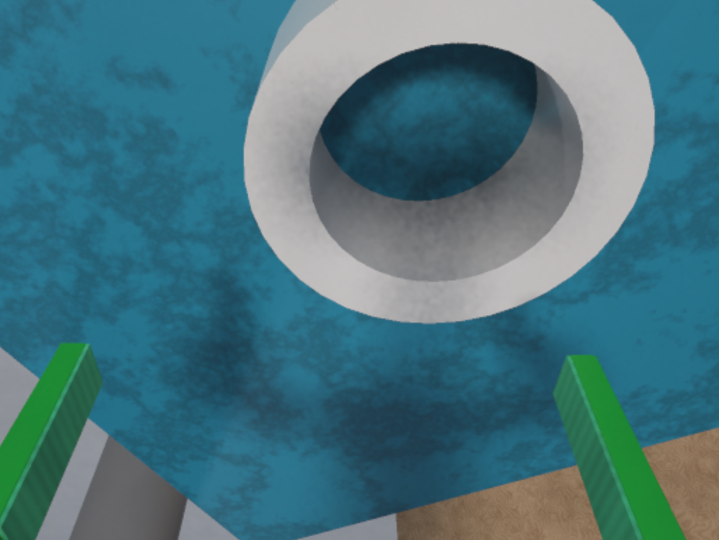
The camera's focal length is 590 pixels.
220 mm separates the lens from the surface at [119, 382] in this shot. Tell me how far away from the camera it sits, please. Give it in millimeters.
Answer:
220
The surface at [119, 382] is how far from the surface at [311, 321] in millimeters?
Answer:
80
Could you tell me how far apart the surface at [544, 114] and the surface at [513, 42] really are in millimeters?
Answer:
43
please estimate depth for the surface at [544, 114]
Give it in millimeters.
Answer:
147
